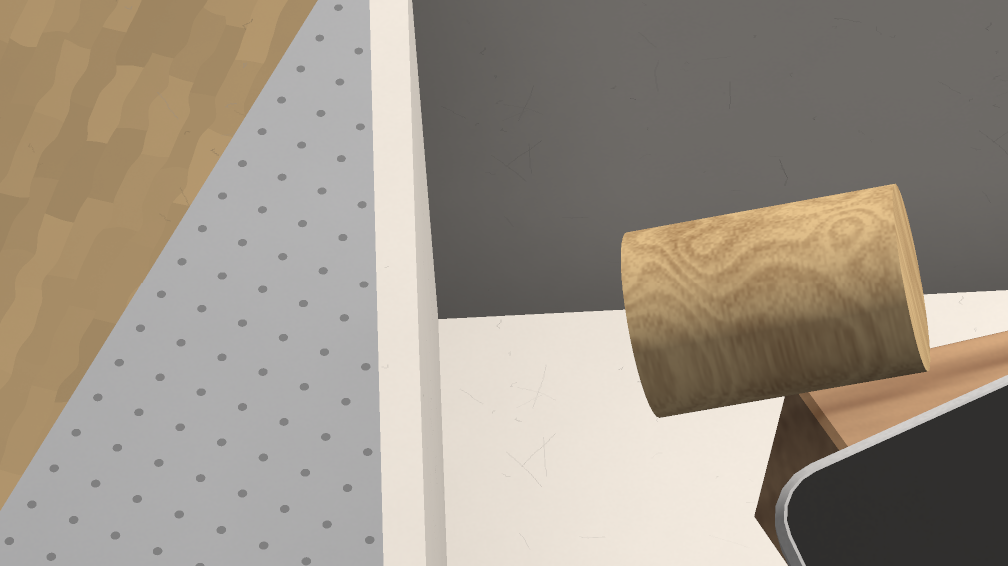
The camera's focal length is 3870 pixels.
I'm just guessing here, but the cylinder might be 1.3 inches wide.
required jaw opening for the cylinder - 1.2 inches
